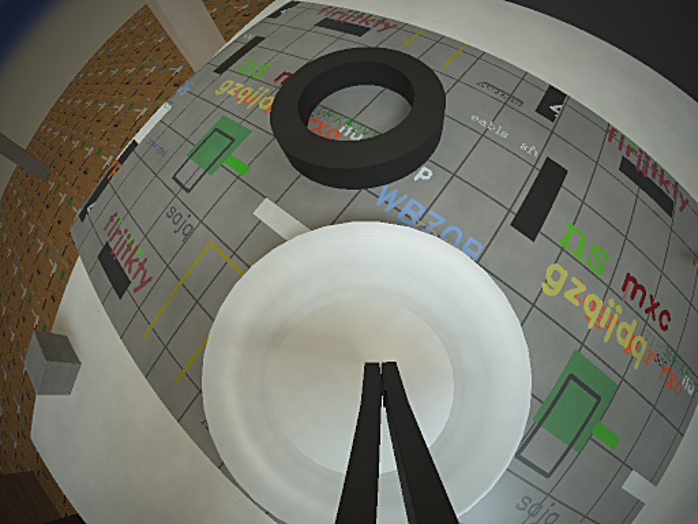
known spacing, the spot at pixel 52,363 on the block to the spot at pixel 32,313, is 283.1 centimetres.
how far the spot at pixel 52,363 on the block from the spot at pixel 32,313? 283.1 centimetres
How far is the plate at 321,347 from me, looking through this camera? 20.5 centimetres
